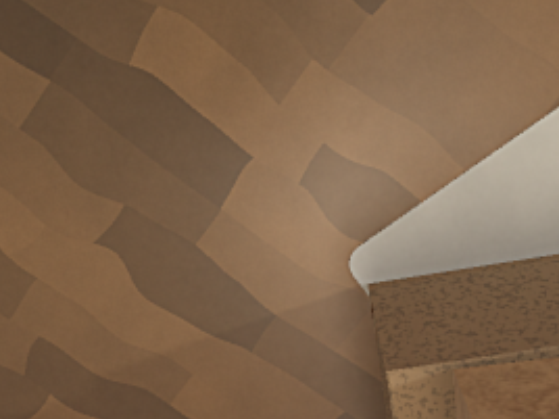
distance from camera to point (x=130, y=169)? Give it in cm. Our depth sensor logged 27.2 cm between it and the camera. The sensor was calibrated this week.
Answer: 27.2 cm
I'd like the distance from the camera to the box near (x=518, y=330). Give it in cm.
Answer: 22.6 cm
